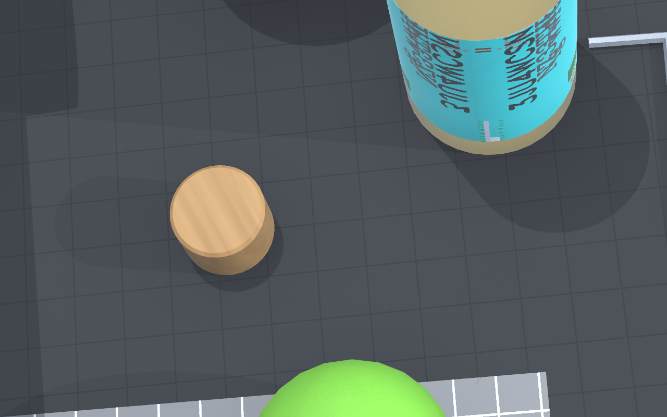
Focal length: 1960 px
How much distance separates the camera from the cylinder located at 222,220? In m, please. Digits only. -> 0.712
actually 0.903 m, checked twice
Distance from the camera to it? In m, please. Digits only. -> 0.903
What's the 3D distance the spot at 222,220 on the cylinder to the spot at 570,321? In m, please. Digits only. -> 0.167
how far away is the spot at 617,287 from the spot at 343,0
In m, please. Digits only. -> 0.197
